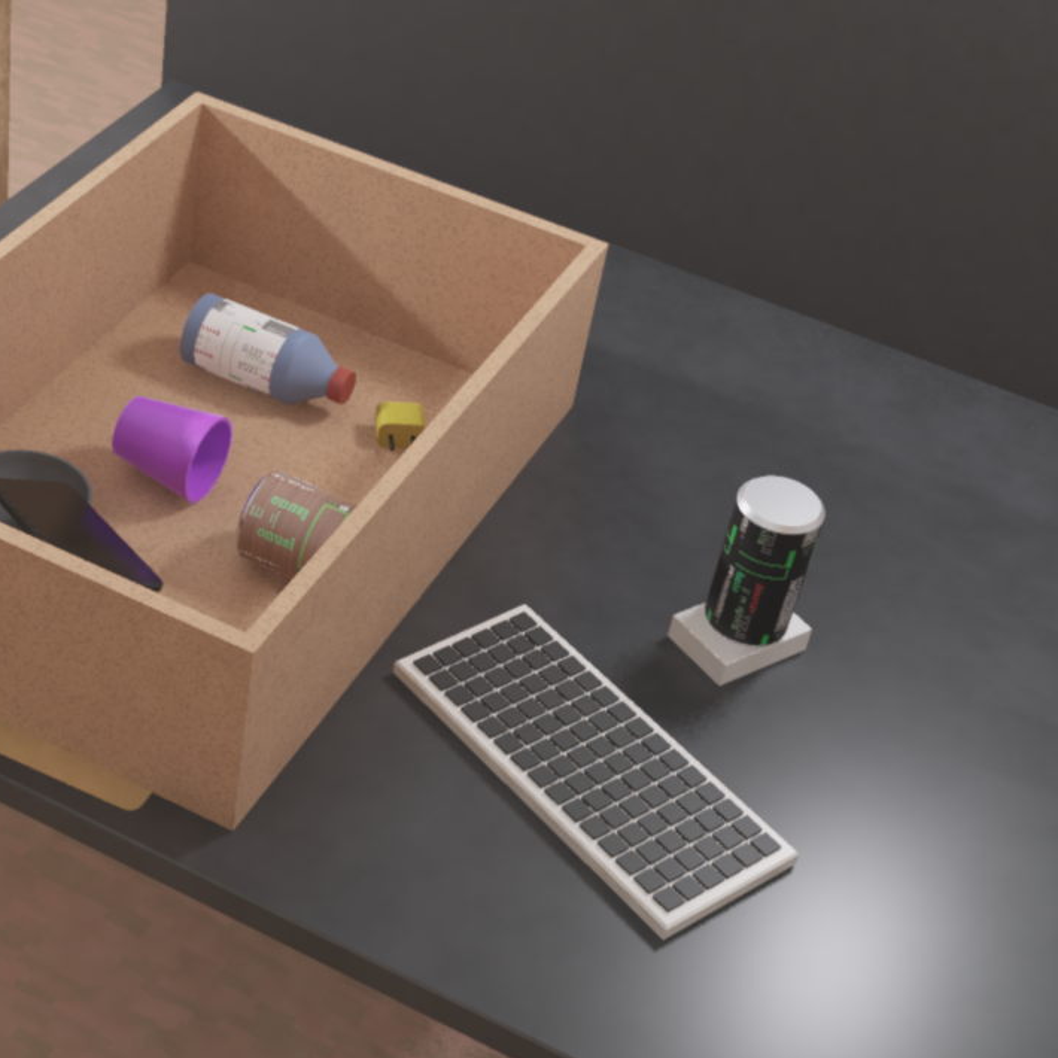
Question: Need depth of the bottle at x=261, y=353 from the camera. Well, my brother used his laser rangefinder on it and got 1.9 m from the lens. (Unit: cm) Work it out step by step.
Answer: Distance from the camera = 190.0 cm (your figure)
There's nothing to calculate: the depth is 190.0 cm.
